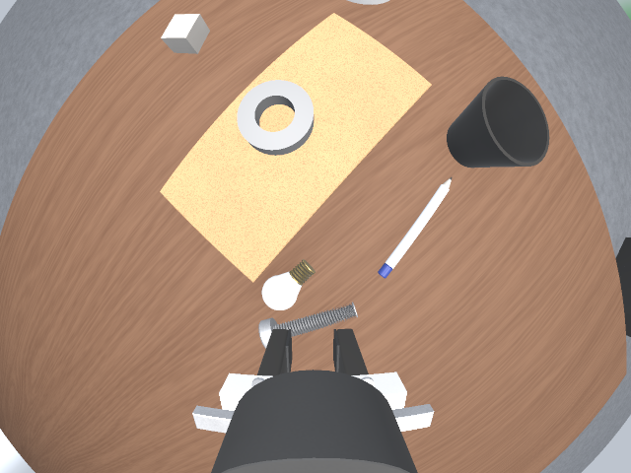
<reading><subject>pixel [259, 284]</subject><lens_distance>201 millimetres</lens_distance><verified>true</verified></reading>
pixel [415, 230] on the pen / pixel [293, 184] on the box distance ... 94 millimetres
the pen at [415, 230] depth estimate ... 189 millimetres
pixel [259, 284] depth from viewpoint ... 201 millimetres
